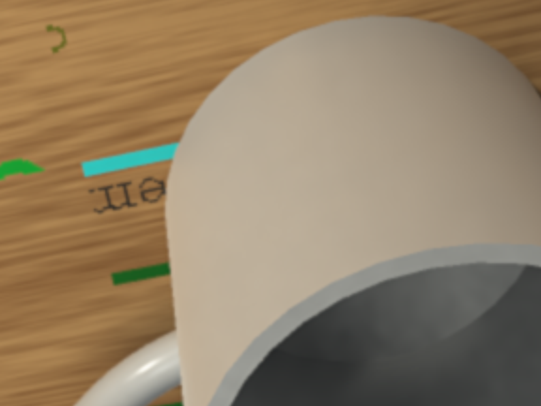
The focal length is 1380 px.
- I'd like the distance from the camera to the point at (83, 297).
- 285 mm.
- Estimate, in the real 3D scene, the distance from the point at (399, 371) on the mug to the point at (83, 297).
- 67 mm.
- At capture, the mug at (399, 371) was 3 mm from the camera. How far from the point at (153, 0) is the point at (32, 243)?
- 56 mm.
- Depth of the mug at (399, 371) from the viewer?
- About 290 mm, going by the photo. Is 3 mm a typo?
